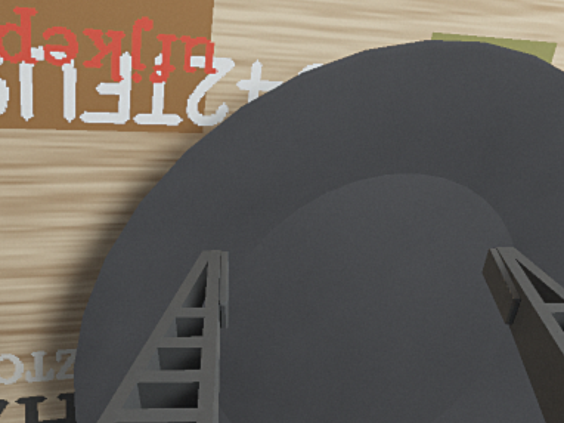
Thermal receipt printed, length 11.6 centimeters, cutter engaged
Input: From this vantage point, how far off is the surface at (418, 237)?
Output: The range from the camera to the surface at (418, 237) is 28.2 centimeters.
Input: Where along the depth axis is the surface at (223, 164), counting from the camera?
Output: Along the camera's viewing axis, the surface at (223, 164) is 22.2 centimeters out.
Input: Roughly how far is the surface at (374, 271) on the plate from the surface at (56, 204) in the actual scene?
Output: From the surface at (374, 271) on the plate to the surface at (56, 204) it is 13.6 centimeters.
